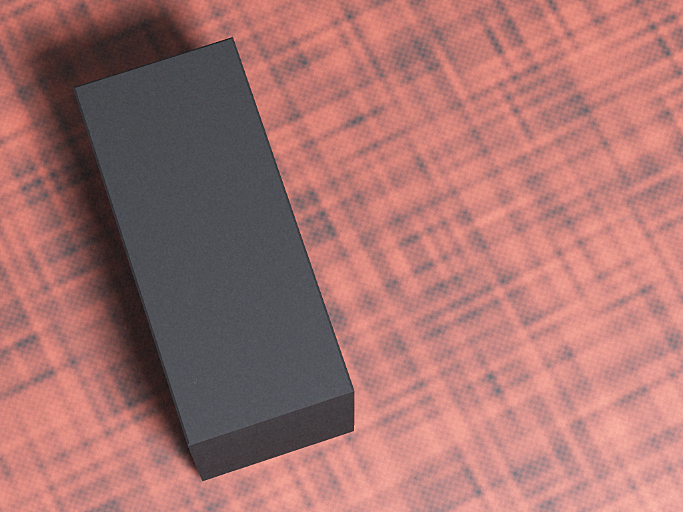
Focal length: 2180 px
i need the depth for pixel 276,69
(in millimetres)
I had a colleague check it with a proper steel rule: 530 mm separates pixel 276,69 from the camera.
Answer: 530 mm
